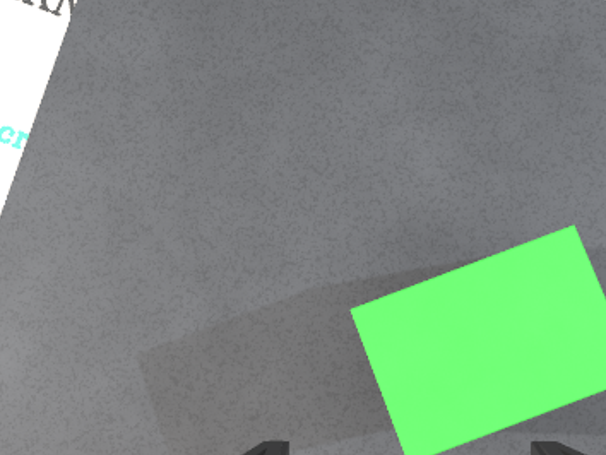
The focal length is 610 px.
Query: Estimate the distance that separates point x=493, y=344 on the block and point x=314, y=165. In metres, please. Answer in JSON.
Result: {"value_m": 0.13}
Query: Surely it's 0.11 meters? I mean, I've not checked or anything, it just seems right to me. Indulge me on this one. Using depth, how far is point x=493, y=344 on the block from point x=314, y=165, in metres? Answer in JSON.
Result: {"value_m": 0.13}
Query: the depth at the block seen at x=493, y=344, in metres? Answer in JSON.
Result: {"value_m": 0.2}
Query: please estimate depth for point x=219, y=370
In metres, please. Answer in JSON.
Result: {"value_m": 0.28}
